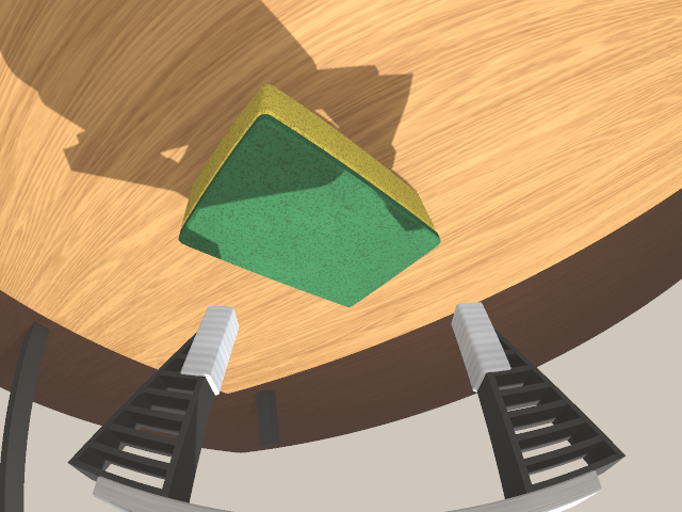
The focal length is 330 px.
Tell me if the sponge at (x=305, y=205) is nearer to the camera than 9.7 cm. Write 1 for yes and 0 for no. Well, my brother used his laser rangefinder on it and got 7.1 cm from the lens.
1.
